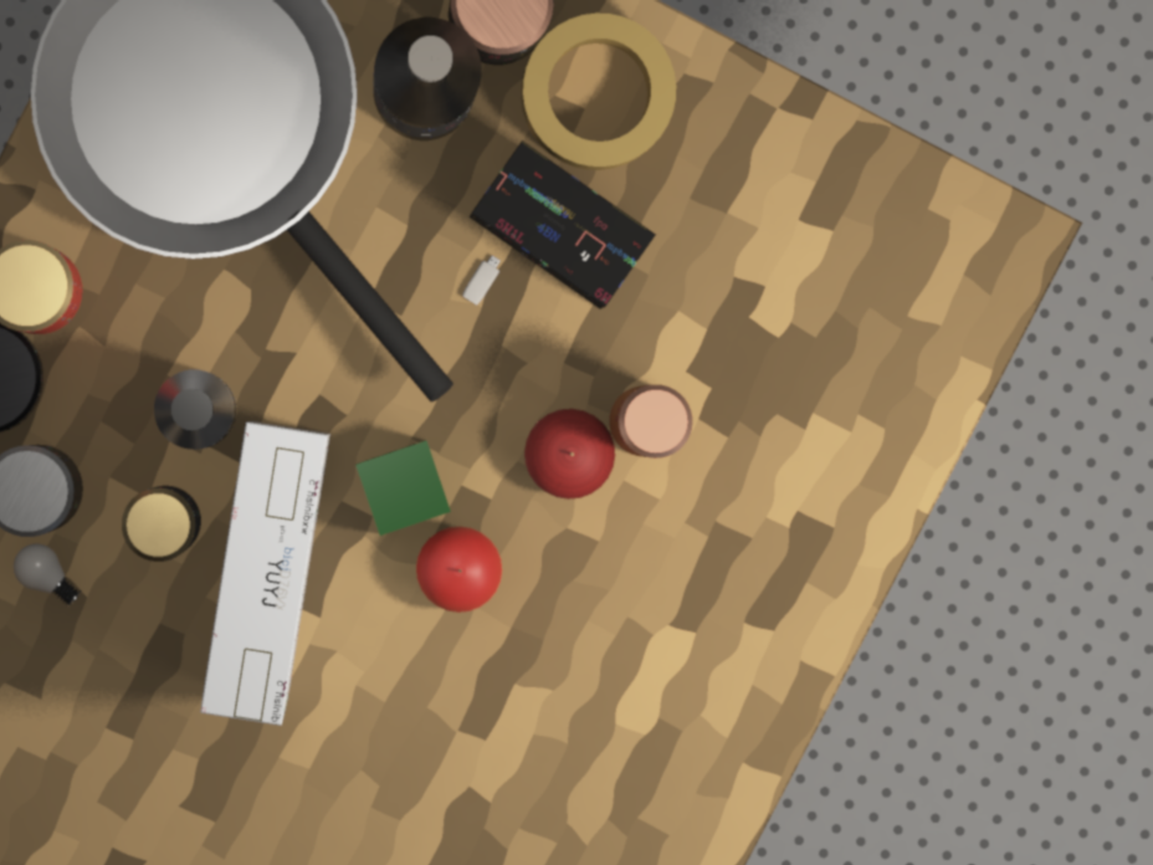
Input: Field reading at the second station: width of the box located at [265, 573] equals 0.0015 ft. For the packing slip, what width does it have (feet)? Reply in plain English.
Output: It looks closer to 0.2 ft, so I'd double-check that 0.0015 ft.
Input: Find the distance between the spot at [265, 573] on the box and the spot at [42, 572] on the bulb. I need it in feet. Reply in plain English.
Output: About 1 ft apart.
